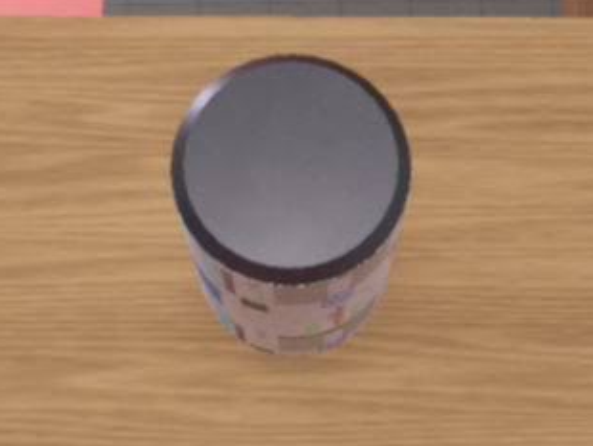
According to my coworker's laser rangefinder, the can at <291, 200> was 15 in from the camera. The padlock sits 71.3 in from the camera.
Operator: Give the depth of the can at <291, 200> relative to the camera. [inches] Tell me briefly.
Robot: No need to estimate: it's 15 in.
